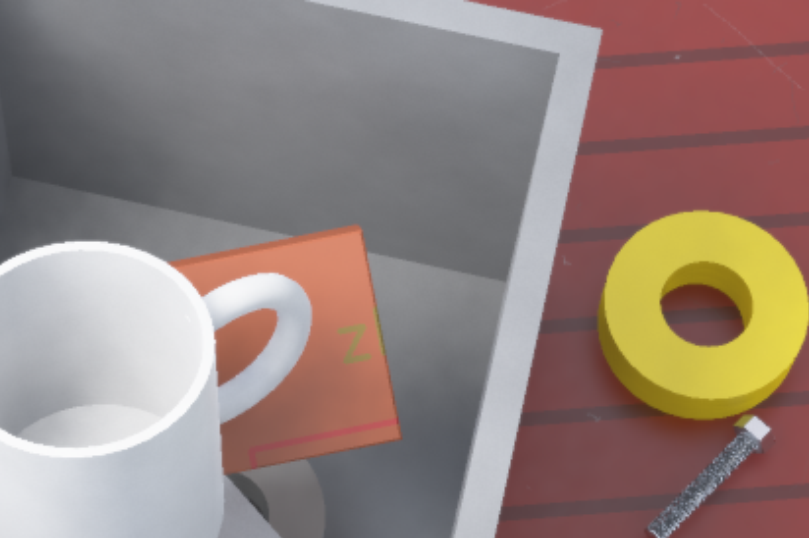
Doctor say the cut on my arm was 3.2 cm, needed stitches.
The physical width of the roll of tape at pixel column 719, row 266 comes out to 6.9 cm.
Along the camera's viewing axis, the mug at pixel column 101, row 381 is 86.2 cm out.
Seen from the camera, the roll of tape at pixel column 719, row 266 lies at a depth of 100.4 cm.
